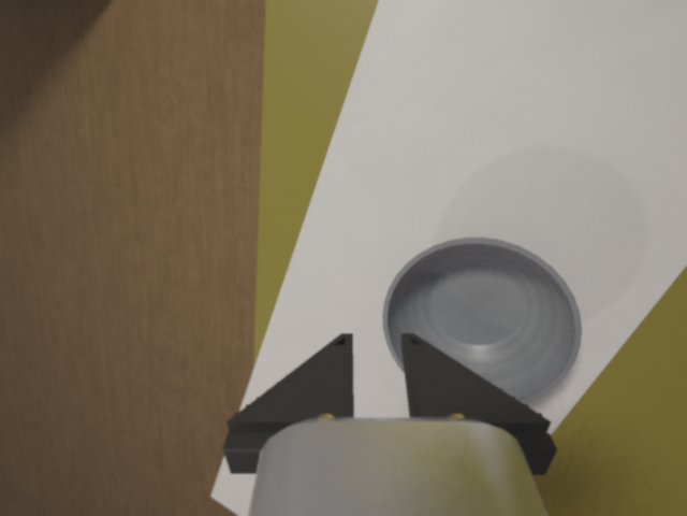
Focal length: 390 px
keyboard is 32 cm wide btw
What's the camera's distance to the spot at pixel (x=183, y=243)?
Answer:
Maybe 133.6 cm.
